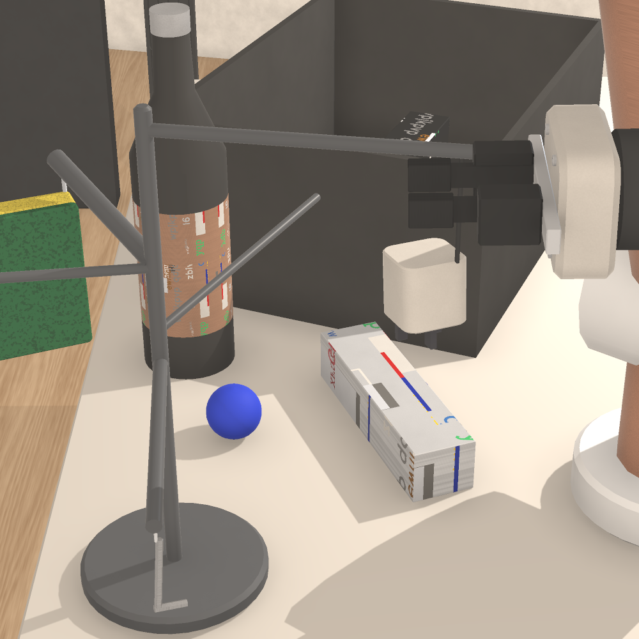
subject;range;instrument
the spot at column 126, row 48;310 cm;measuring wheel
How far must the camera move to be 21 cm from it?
That would be 289 cm.

